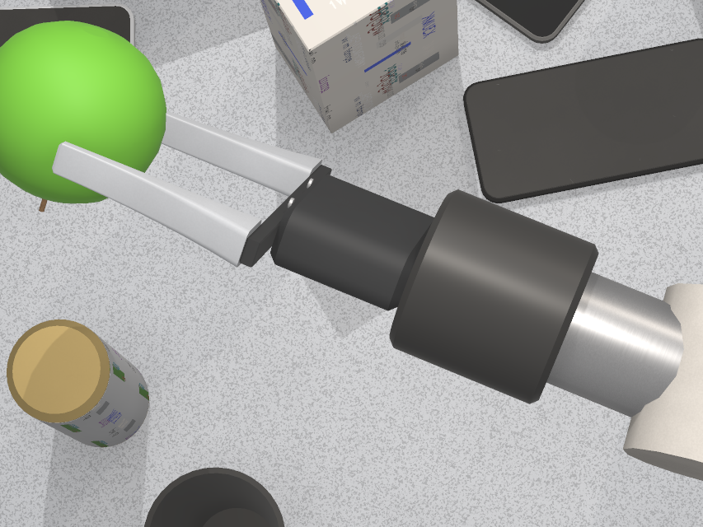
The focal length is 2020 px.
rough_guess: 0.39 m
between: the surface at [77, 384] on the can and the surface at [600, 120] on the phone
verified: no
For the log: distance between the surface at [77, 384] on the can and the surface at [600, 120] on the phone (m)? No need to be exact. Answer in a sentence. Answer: The distance from the surface at [77, 384] on the can to the surface at [600, 120] on the phone is 0.34 m.
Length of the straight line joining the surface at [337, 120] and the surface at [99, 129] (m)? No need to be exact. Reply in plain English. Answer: Straight-line distance, the surface at [337, 120] to the surface at [99, 129]: 0.32 m.
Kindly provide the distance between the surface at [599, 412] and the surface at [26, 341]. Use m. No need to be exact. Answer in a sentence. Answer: The vector from the surface at [599, 412] to the surface at [26, 341] has a length of 0.33 m.
